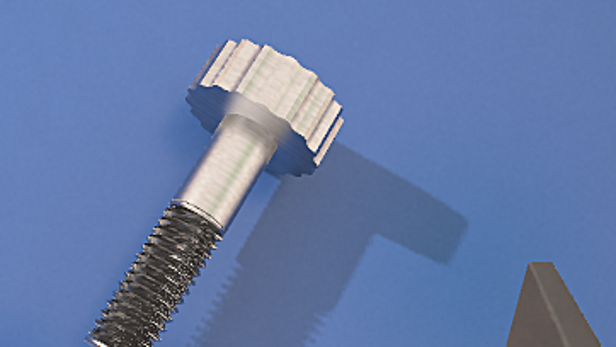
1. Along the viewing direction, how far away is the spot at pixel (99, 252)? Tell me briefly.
Somewhere near 26.1 centimetres.
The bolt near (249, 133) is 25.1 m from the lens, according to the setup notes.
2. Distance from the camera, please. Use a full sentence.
I think there's been a mix-up: it looks like 25.1 centimetres, not 25.1 m.
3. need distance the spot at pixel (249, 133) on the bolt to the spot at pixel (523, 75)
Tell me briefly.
My estimate is 13.1 centimetres.
